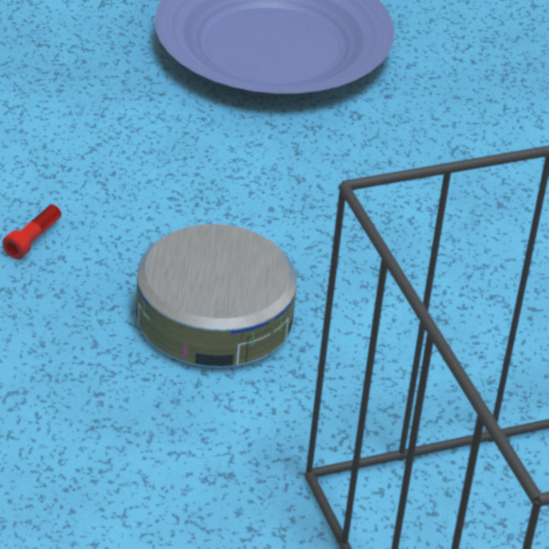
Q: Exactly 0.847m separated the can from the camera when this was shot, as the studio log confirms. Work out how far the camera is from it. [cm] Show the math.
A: Depth: about 84.7 cm (as stated)
So the depth is 84.7 cm.
